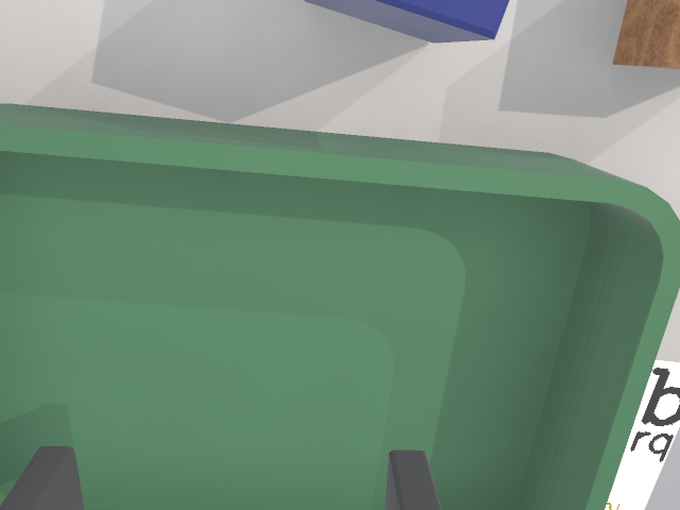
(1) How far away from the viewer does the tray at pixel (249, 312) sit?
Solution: 227 mm
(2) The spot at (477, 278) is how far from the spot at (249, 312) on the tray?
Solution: 92 mm
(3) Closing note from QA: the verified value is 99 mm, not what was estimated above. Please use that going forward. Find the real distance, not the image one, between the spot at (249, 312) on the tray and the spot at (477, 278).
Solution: 99 mm
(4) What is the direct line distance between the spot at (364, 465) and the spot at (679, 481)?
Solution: 1647 mm
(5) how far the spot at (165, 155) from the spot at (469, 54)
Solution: 122 mm
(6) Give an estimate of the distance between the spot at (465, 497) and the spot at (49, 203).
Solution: 237 mm
